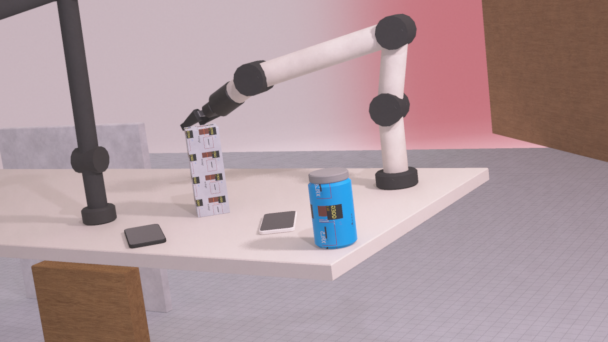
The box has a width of 0.07 metres.
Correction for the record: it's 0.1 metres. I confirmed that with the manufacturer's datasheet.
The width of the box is 0.1 metres.
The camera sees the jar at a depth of 2.27 metres.
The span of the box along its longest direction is 0.28 metres.
